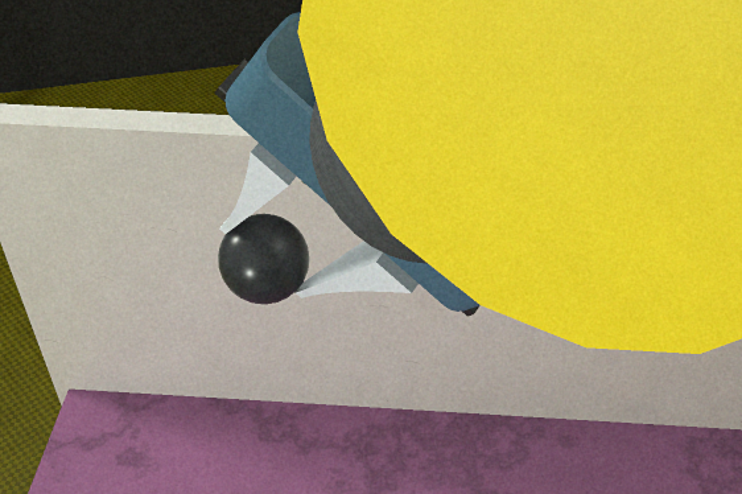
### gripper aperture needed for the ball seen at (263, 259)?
3.8 cm

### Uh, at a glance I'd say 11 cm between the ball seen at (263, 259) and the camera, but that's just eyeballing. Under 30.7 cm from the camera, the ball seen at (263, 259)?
No

